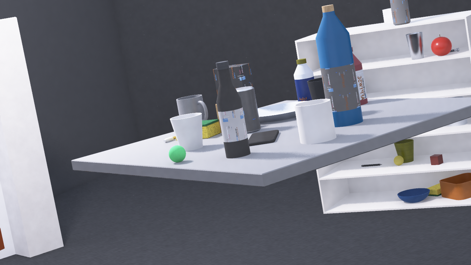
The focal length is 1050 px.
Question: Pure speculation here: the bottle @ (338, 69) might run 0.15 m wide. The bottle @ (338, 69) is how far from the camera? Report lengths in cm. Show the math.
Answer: True size ≈ 8.7 cm
Edge pixels: (320, 68), (353, 63)
Size in the image = √((353 − 320)² + (68 − 63)²) = 33 px
Distance = focal length × true size ÷ size in the image = 1050 × 8.7 ÷ 33 = 276.8 cm
